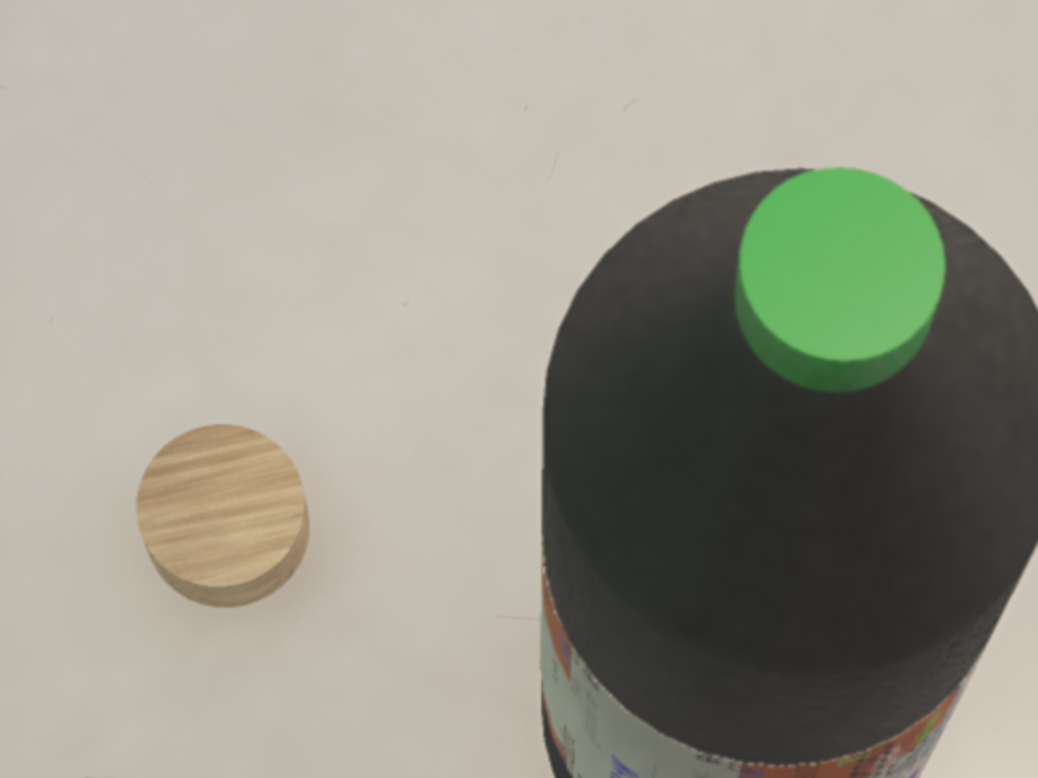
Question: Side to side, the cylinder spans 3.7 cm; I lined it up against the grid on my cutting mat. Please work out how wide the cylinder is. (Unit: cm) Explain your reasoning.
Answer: Physical size = 3.7 cm, as given
So the width is 3.7 cm.
